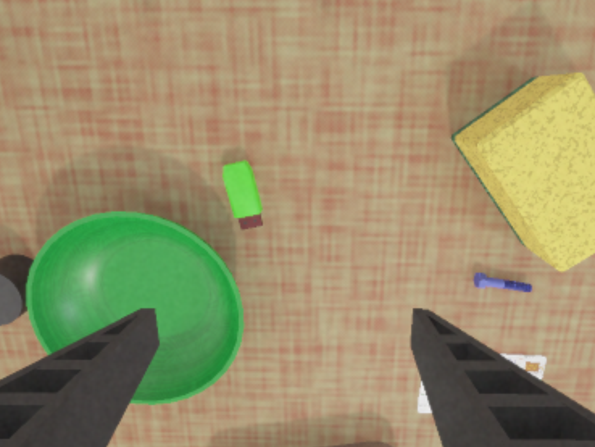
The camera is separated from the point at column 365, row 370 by 271 mm.
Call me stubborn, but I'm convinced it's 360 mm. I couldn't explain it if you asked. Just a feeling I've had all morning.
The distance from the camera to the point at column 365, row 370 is 271 mm.
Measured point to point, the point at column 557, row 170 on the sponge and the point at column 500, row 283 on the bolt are 88 mm apart.
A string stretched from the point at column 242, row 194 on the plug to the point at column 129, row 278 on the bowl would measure 101 mm.
